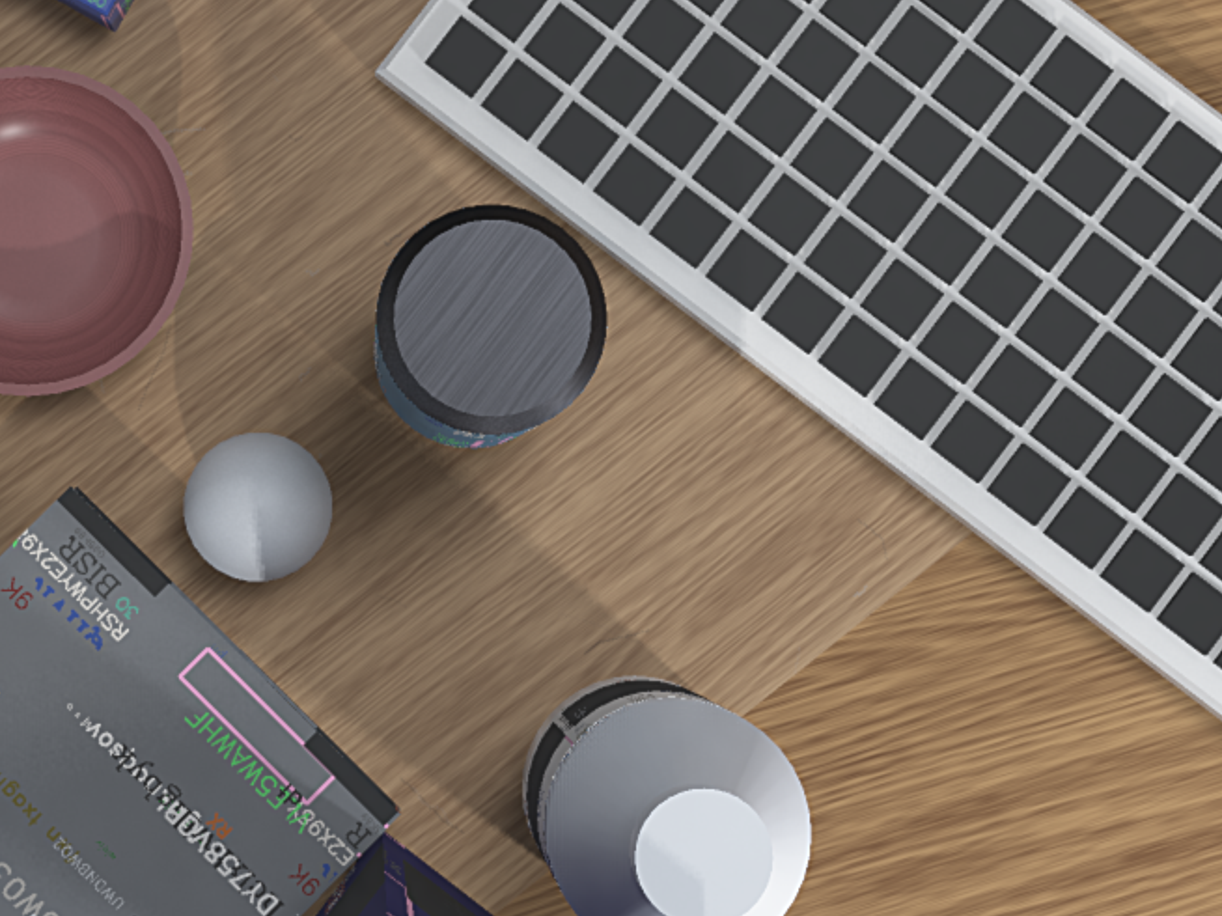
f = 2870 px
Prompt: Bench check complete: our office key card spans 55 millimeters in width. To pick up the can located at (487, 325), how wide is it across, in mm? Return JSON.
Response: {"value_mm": 54}

